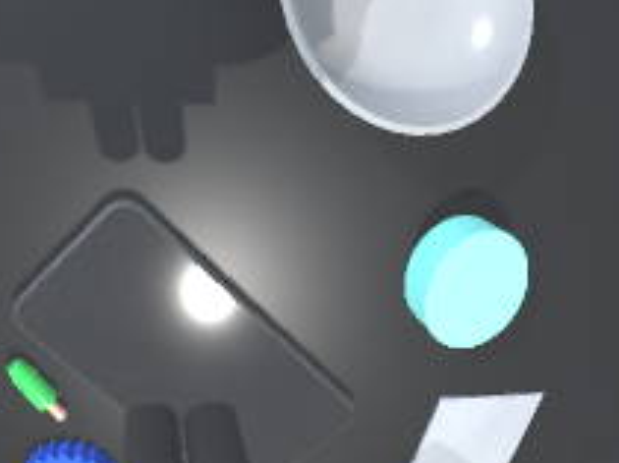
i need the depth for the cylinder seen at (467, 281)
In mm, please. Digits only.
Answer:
221
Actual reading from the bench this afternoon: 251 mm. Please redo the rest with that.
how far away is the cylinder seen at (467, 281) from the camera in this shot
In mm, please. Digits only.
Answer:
251
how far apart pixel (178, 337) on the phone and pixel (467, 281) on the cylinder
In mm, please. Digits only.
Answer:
142
